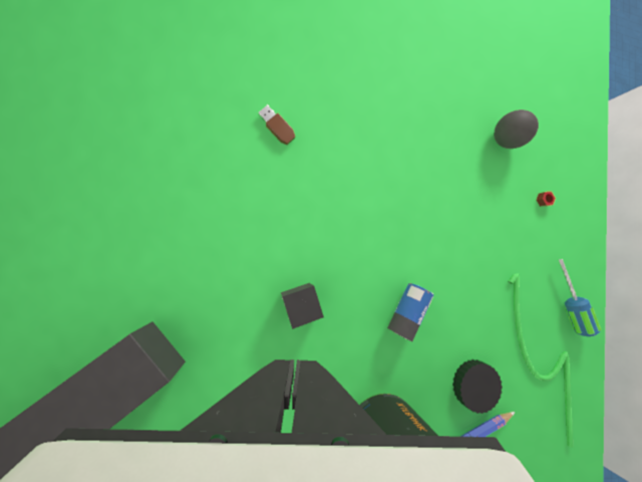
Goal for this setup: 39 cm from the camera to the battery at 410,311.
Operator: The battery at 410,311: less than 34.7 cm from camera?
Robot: Yep.
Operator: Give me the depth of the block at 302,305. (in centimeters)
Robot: 22.7 cm.
